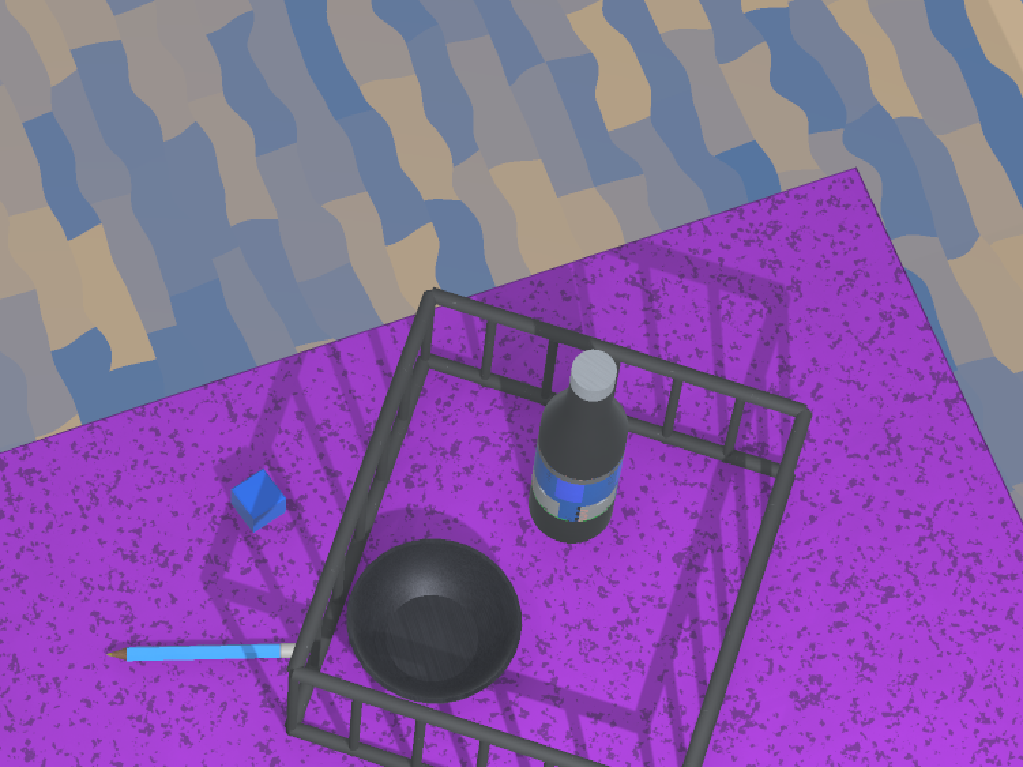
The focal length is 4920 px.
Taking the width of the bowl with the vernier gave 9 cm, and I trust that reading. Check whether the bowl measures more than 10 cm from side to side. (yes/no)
No
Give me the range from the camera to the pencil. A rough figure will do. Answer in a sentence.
Measured from the camera, the pencil is 260 cm away.
